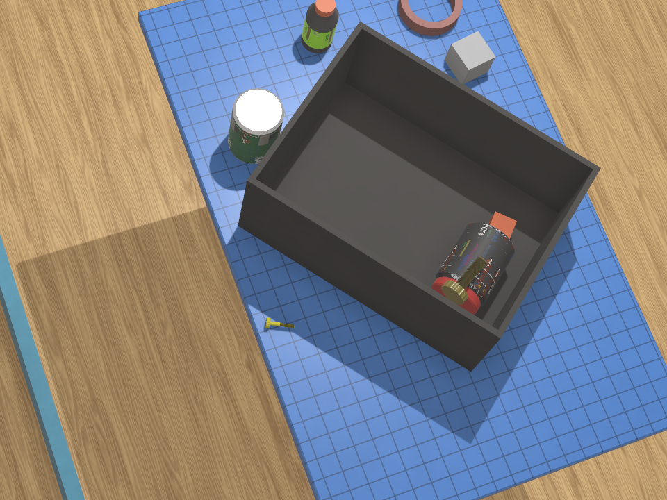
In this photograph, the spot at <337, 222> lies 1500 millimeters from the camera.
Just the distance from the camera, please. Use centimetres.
150cm
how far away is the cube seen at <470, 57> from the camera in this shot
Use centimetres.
155cm
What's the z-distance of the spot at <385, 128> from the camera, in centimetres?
155cm
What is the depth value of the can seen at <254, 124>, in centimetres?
144cm
